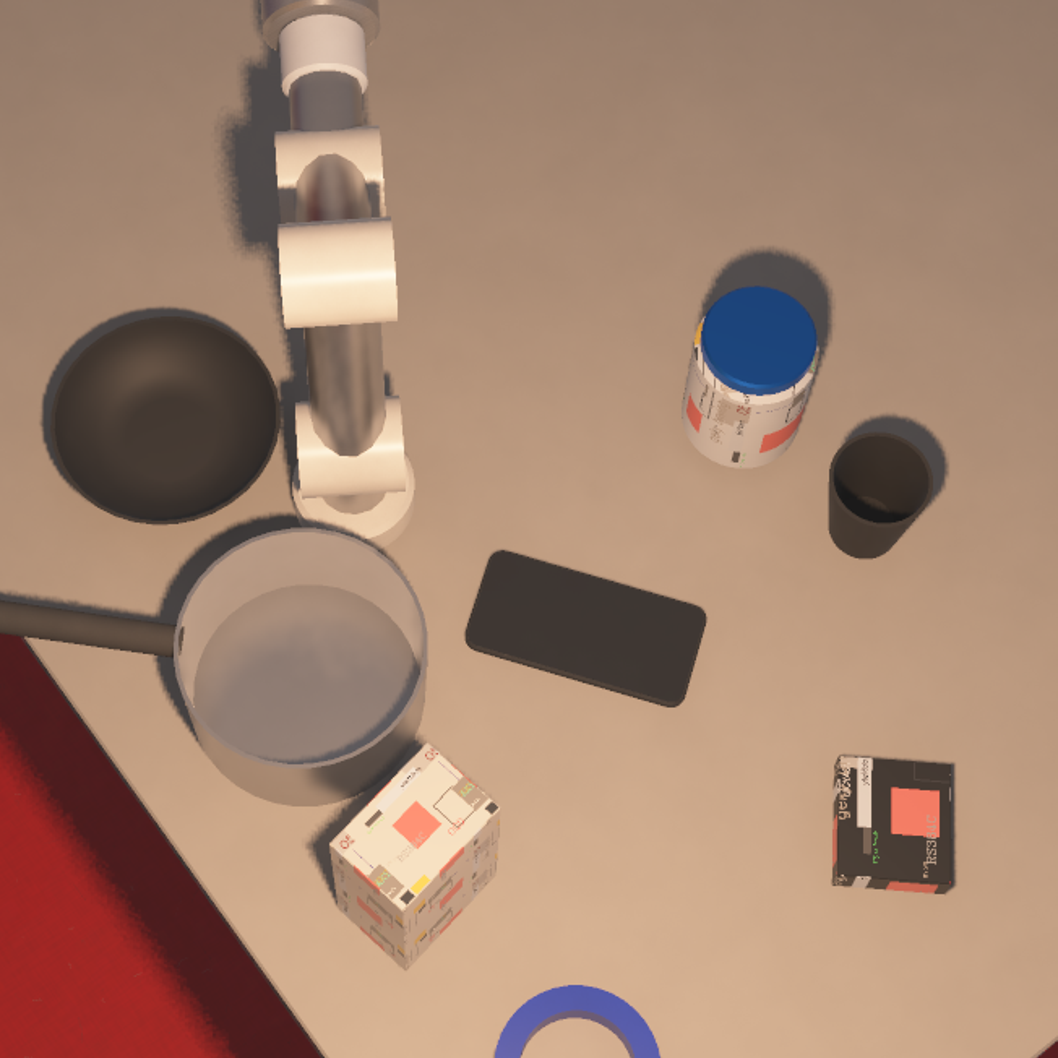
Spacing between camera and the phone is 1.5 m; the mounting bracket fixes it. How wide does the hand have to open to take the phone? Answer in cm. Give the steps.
Distance = 150.0 cm (given)
Edge pixels: (571, 677), (600, 577)
Span in pixels = √((600 - 571)² + (677 - 577)²) = 104 px
Focal length ≈ 2620 px
Physical span = distance × span in pixels / focal length = 150.0 × 104 / 2620 = 6.0 cm
